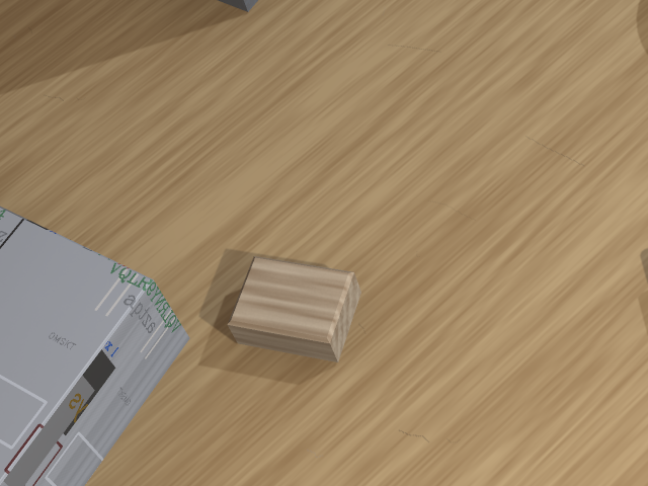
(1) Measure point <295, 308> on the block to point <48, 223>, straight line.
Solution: 122mm
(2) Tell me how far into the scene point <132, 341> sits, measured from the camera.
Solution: 400mm
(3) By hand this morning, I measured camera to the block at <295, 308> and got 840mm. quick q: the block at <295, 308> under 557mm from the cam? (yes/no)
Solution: No
